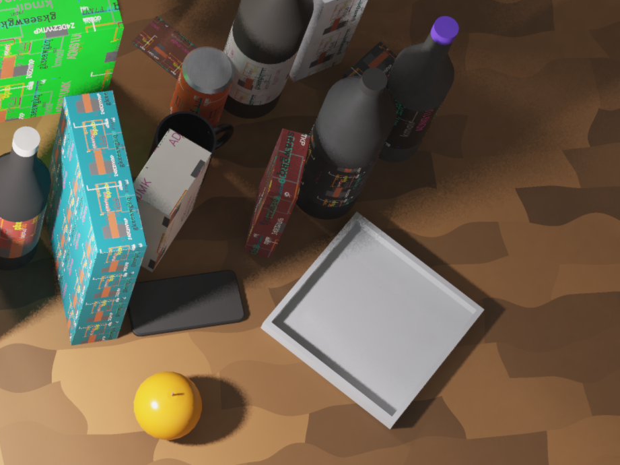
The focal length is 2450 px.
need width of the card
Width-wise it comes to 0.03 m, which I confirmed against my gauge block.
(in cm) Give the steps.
Actual size ≈ 3.0 cm (given)
There's nothing to calculate: the width is 3.0 cm.
